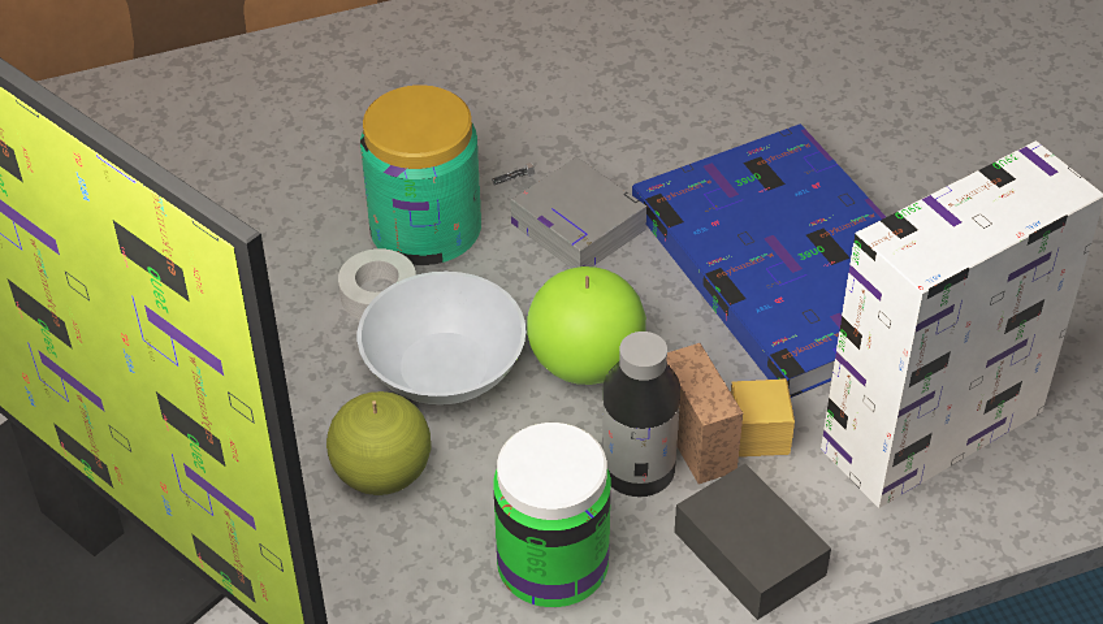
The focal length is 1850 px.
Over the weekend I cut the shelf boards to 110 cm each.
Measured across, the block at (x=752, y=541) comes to 6.4 cm.
